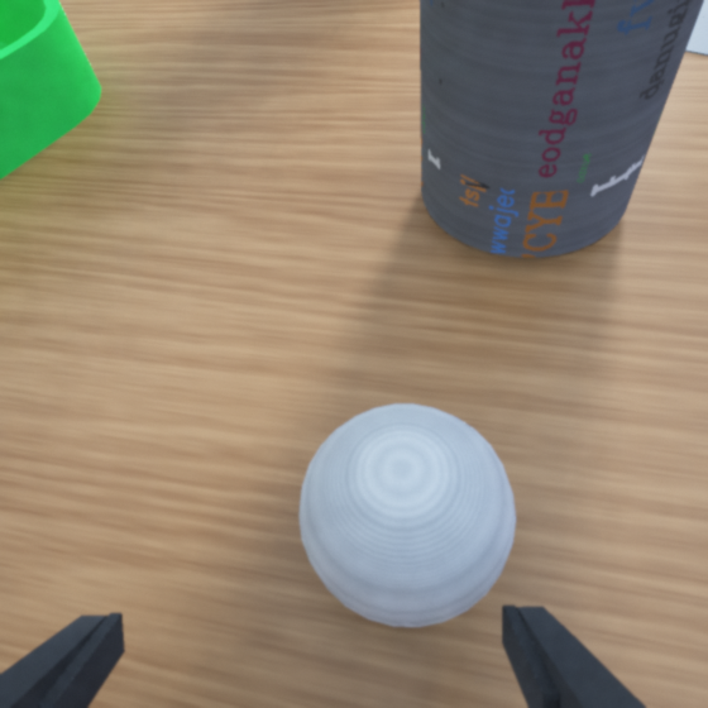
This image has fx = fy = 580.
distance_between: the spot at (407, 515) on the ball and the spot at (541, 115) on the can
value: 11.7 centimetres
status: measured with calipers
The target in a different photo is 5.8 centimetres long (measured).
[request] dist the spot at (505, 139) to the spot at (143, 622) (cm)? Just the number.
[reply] 17.2
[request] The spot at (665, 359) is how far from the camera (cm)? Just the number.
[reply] 18.7
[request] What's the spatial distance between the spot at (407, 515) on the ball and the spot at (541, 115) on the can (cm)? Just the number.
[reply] 11.7
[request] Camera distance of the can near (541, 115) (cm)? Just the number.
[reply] 16.3
